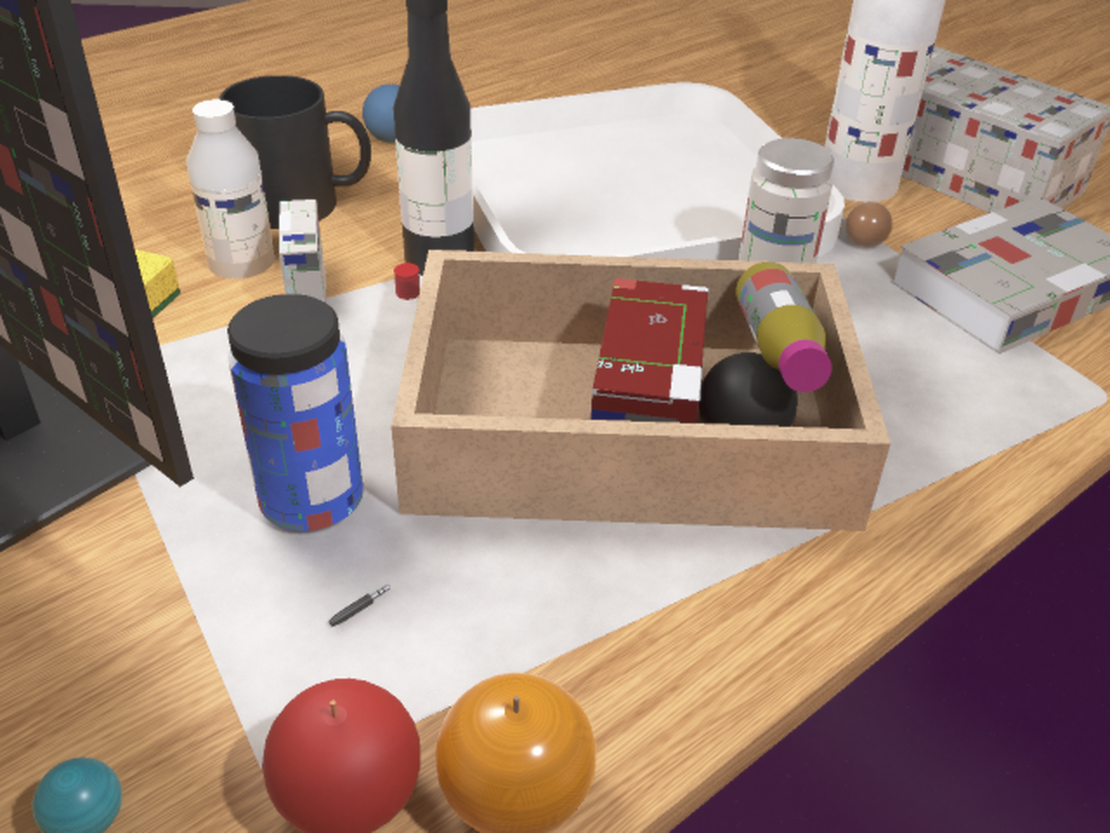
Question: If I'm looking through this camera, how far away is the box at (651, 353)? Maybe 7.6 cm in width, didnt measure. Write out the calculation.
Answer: True span ≈ 6.5 cm
Edges: (601, 348), (701, 356)
Apparent span = √((701 - 601)² + (356 - 348)²) = 100 px
Focal length ≈ 1100 px
Depth = focal length × true span / apparent span = 1100 × 6.5 / 100 = 71.5 cm
